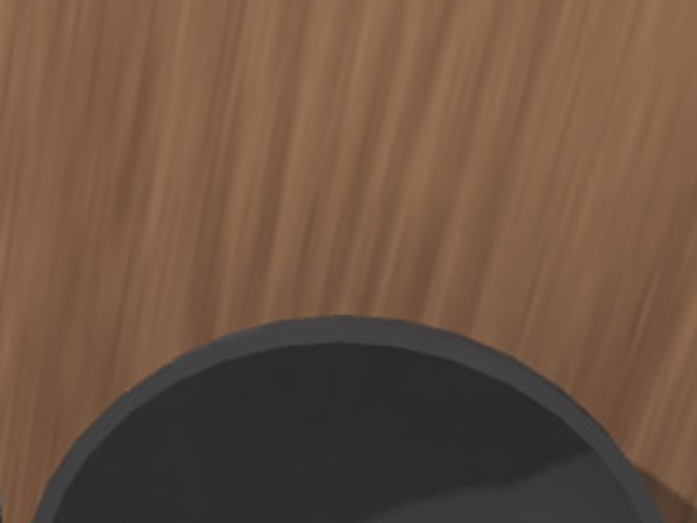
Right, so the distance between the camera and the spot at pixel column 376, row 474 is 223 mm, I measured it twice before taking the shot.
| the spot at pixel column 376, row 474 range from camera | 223 mm. |
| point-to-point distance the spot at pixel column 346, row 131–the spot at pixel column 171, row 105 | 28 mm. |
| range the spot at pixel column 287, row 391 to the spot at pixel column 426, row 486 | 30 mm. |
